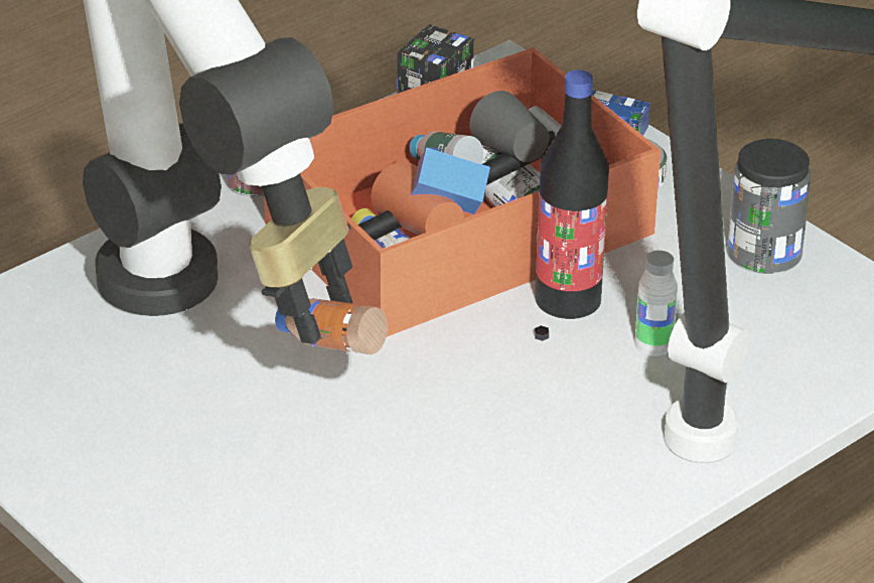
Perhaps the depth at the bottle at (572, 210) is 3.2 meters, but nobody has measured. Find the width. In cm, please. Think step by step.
Depth: about 304.0 cm
Edge pixels: (539, 192), (607, 195)
Span in pixels = sqrt((607 - 539)^2 + (195 - 192)^2) = 68 px
Focal length: about 2760 px
Real span = depth * span in pixels / focal length = 304.0 * 68 / 2760 = 7.5 cm
